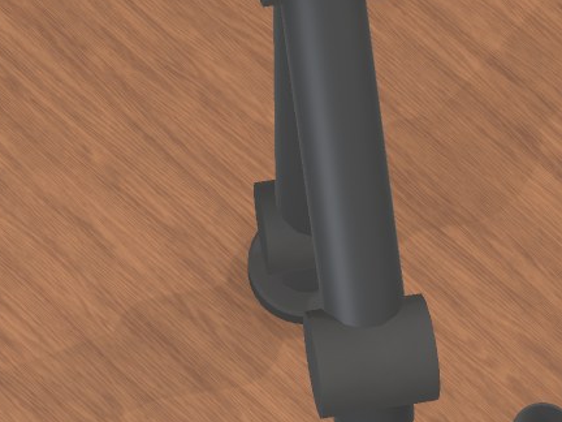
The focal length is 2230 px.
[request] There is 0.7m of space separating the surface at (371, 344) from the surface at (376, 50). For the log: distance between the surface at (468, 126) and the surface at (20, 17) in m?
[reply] 0.52
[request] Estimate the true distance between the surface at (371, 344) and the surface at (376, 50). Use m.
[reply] 0.7
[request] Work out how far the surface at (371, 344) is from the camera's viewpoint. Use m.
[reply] 1.89
